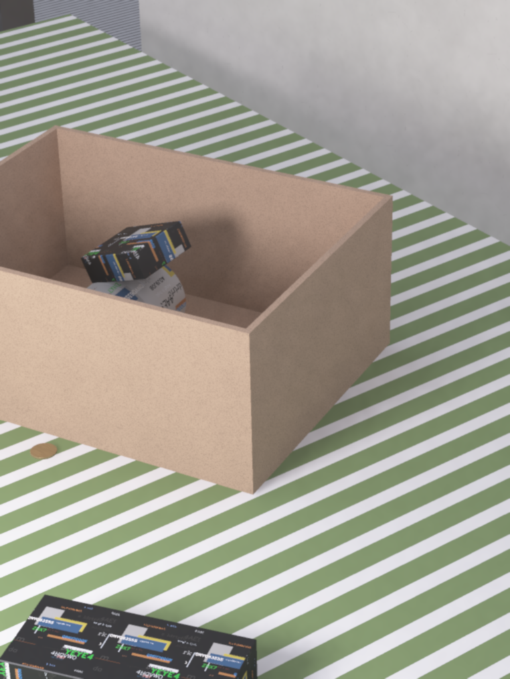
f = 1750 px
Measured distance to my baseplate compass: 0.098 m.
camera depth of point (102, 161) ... 1.88 m
